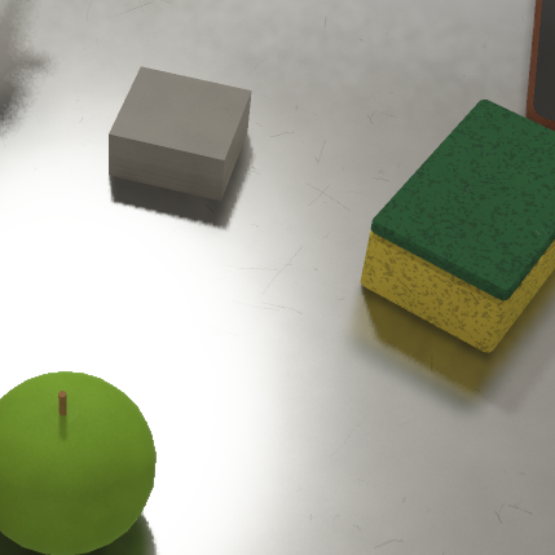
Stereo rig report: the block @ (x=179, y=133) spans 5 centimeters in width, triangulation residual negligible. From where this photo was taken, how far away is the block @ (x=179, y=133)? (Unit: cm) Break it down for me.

Real span = 5.0 cm, as given
Edge pixels: (116, 118), (241, 147)
Apparent span = sqrt((241 - 116)^2 + (147 - 118)^2) = 128 px
Focal length: about 1450 px
Distance from the camera = focal length * real span / apparent span = 1450 * 5.0 / 128 = 56.6 cm
